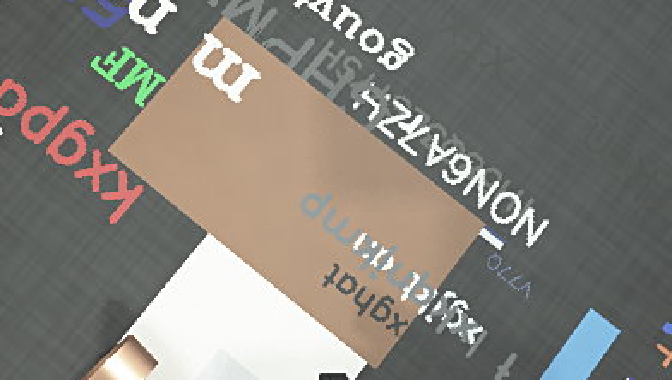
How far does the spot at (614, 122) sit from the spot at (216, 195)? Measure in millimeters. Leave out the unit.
208
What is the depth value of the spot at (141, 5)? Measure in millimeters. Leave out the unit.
288
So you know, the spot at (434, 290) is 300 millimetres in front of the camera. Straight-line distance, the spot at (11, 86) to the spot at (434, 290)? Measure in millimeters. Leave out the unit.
230
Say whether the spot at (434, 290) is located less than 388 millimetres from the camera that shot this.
yes
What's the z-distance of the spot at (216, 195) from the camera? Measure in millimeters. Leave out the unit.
278
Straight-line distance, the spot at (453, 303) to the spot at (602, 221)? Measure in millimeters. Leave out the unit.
88
